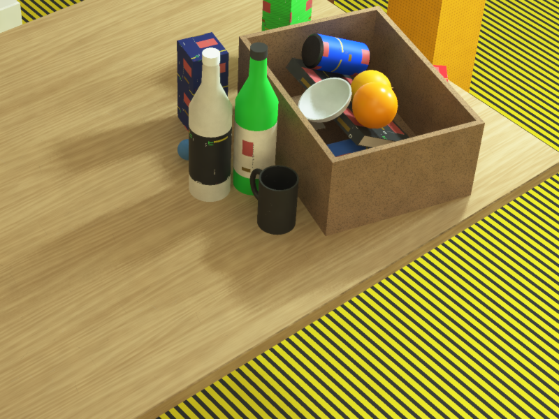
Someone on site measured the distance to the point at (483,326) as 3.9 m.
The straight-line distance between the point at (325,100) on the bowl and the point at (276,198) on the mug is 0.3 m.
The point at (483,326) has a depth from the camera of 3.9 m.
